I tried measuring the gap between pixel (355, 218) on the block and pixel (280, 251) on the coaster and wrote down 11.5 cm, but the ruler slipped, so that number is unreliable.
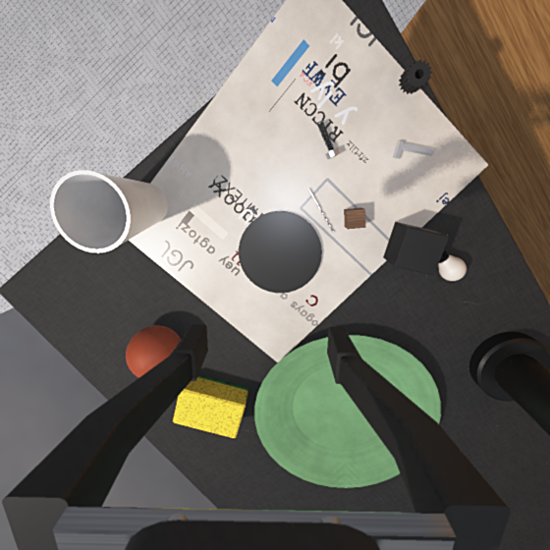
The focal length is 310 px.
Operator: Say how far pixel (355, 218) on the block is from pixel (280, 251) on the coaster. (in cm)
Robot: 9.4 centimetres
